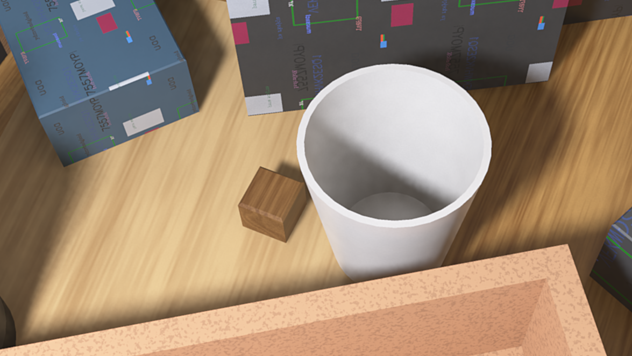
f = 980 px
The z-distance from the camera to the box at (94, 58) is 0.479 m.
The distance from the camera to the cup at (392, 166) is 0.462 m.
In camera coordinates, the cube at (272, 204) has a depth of 0.455 m.
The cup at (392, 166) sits 0.462 m from the camera.
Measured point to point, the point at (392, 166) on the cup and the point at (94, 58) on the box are 0.153 m apart.
